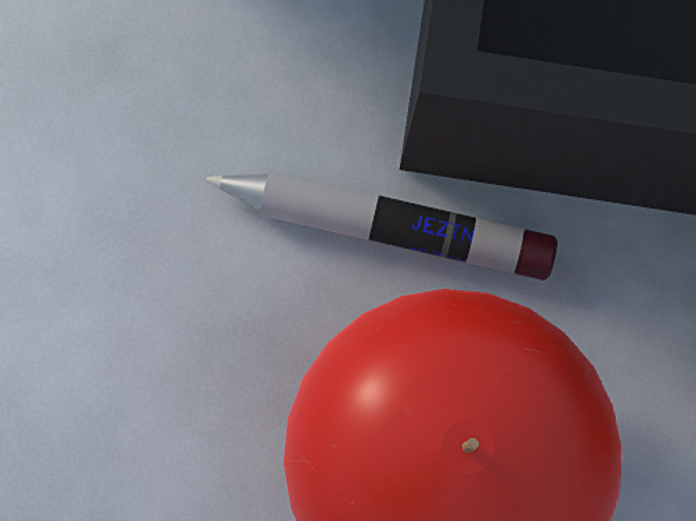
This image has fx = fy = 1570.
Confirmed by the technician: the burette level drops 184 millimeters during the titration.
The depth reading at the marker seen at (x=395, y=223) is 420 millimeters.
